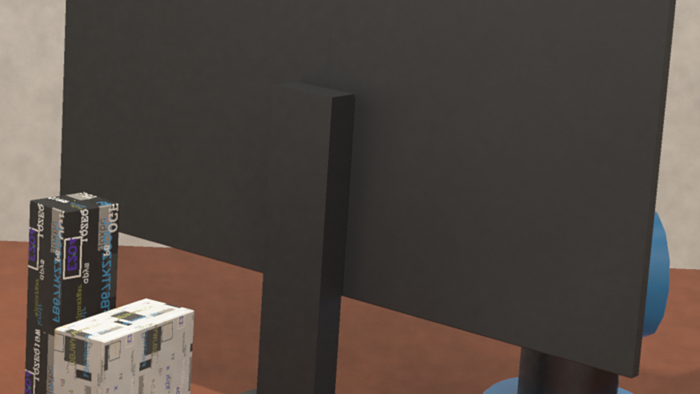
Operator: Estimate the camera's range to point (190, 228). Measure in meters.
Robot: 1.6 m
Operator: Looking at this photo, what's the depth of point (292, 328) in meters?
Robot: 1.5 m
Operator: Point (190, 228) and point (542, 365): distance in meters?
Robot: 0.3 m
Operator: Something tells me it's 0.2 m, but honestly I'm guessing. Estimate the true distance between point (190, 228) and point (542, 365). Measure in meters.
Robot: 0.3 m
